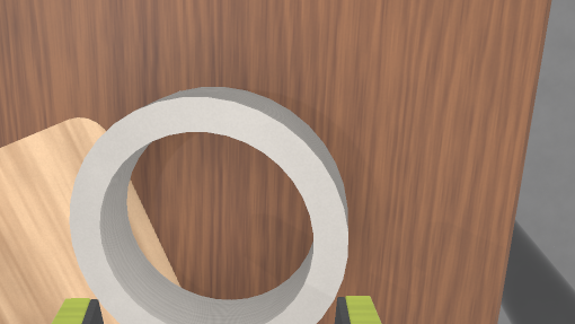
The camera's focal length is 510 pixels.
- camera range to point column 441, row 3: 171 mm.
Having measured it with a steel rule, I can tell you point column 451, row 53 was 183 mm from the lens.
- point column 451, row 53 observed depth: 183 mm.
